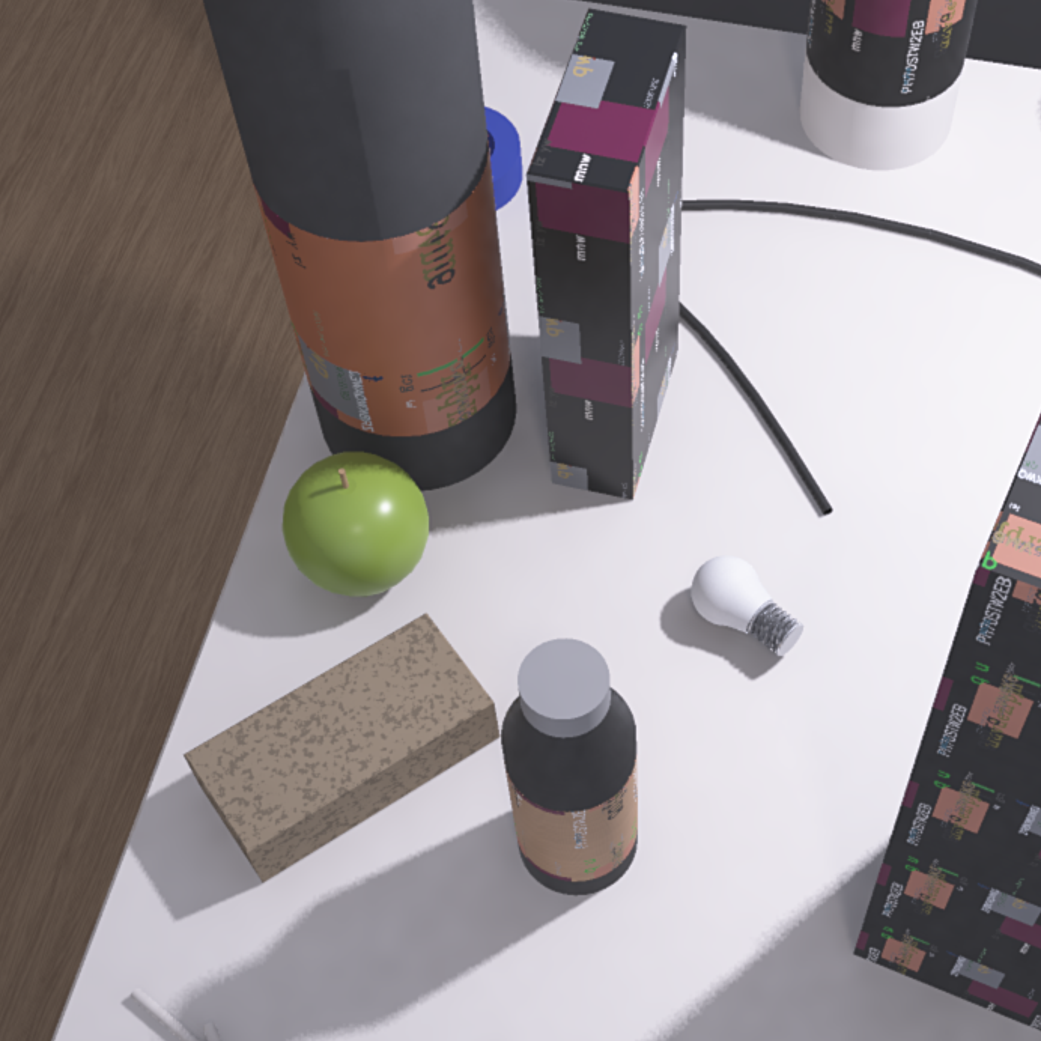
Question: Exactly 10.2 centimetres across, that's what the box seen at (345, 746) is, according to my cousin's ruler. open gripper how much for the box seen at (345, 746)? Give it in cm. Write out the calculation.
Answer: True size ≈ 10.2 cm (given)
There's nothing to calculate: the width is 10.2 cm.
